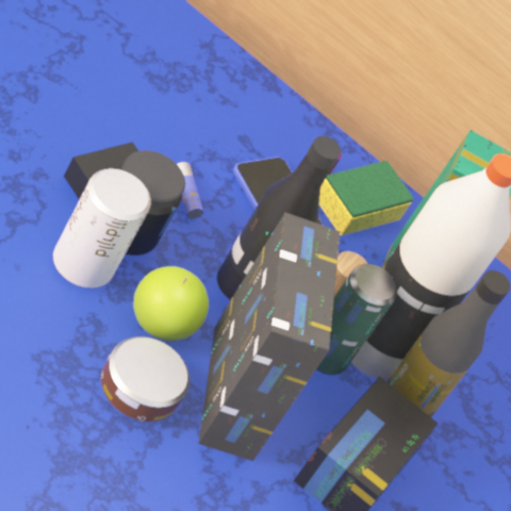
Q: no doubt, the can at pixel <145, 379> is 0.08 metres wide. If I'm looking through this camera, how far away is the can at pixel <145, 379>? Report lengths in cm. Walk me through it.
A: Real size = 8.0 cm (your figure)
Edge pixels: (108, 357), (180, 400)
Size in the image = √((180 − 108)² + (400 − 357)²) = 84 px
Focal length ≈ 2300 px
Depth = focal length × real size / size in the image = 2300 × 8.0 / 84 = 219.0 cm
